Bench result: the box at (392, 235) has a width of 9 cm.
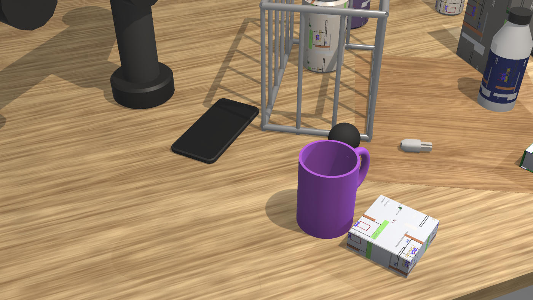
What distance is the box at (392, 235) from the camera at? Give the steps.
True size = 9.0 cm (given)
Opposite edges: (360, 217), (425, 250)
Size in pixels = √((425 − 360)² + (250 − 217)²) = 73 px
Focal length ≈ 580 px
Depth = focal length × true size ÷ size in pixels = 580 × 9.0 ÷ 73 = 71.5 cm
